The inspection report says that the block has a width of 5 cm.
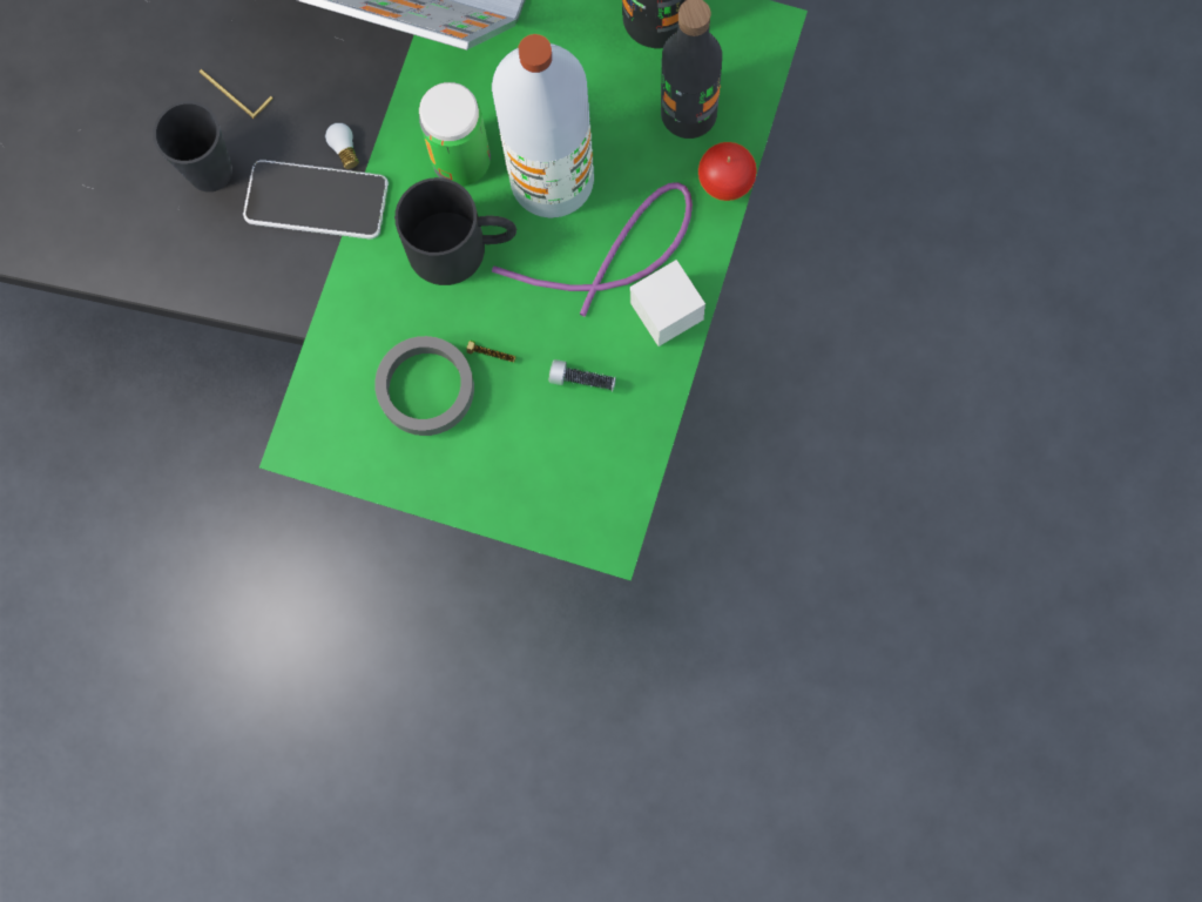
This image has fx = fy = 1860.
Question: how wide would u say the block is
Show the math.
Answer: Physical size = 5.0 cm, as given
So the width is 5.0 cm.
